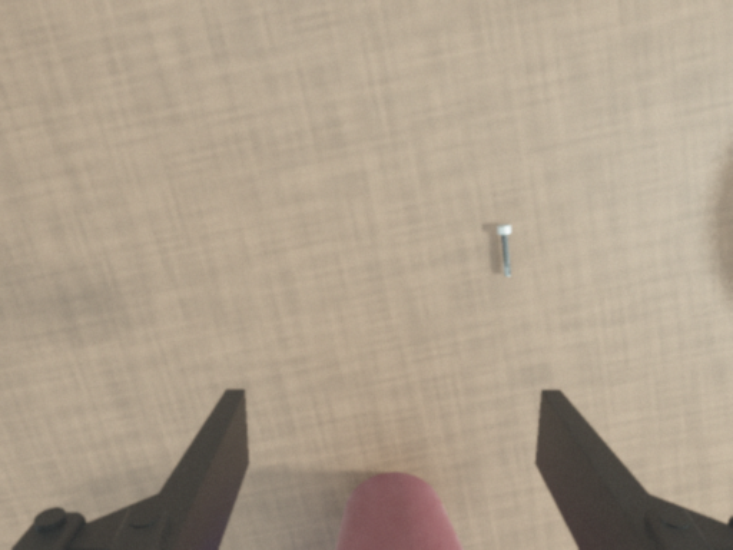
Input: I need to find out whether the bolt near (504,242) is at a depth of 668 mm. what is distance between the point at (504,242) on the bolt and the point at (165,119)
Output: Somewhere around 141 mm.
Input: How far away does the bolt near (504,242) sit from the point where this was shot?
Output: 226 mm.
